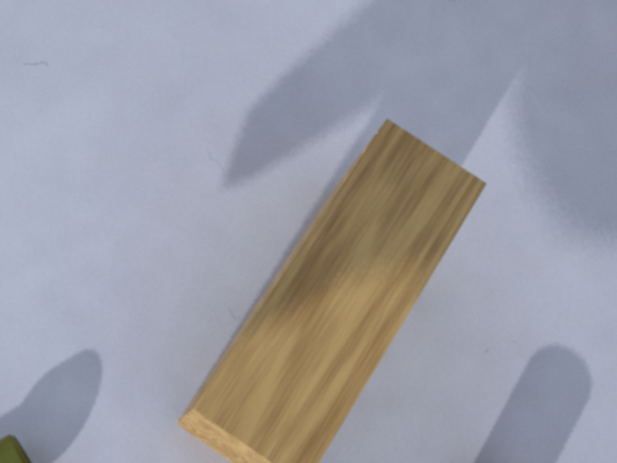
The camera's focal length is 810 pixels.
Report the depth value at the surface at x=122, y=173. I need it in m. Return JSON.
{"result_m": 0.181}
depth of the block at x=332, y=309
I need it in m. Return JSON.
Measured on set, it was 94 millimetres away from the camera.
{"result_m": 0.094}
